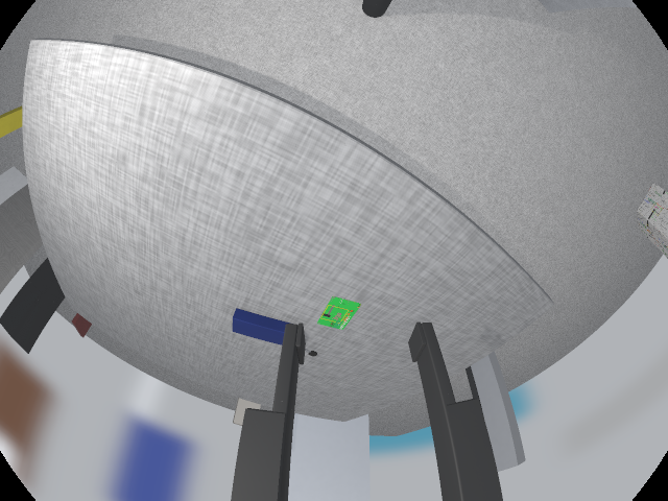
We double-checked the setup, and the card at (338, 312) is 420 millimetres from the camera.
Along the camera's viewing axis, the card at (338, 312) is 420 millimetres out.
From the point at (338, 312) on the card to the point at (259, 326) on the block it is 149 millimetres.
